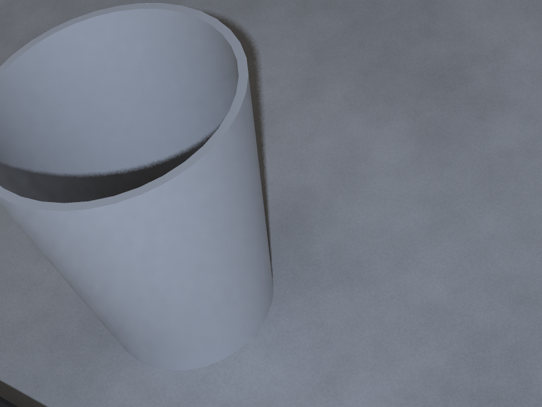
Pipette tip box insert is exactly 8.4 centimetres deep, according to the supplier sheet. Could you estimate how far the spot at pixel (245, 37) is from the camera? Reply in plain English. The depth is 48.9 centimetres.
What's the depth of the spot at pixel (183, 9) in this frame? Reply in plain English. Estimated at 33.6 centimetres.
